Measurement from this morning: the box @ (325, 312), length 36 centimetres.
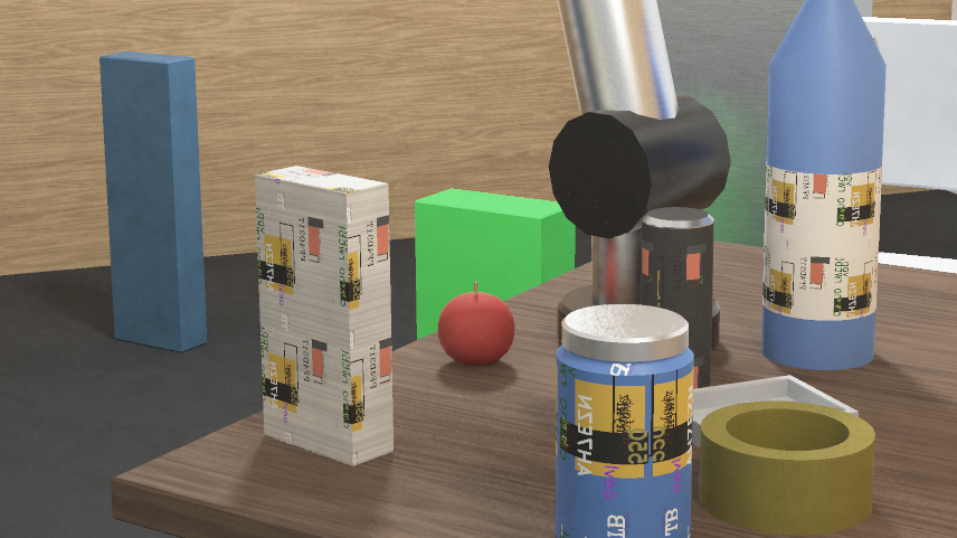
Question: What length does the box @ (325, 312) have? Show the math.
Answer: Physical size = 36.0 cm, as given
Answer: 36.0 cm
